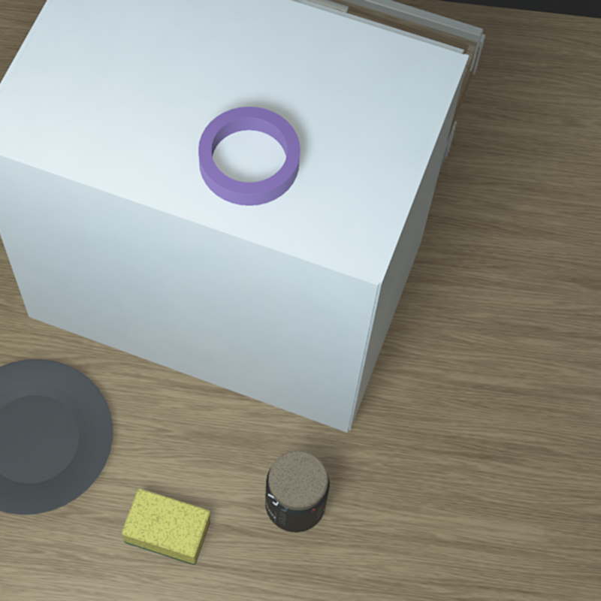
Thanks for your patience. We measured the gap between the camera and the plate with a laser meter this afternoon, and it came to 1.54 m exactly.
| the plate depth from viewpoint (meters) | 1.54 |
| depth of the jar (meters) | 1.42 |
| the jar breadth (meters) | 0.07 |
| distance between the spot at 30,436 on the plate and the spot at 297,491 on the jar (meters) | 0.33 |
